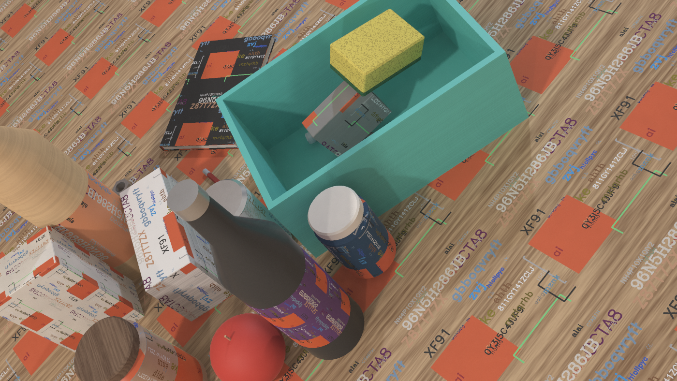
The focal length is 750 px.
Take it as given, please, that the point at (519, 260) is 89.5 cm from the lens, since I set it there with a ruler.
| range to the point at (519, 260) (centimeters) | 89.5 |
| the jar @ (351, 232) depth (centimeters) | 87.5 |
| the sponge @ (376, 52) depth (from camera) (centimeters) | 96.2 |
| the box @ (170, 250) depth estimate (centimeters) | 98.2 |
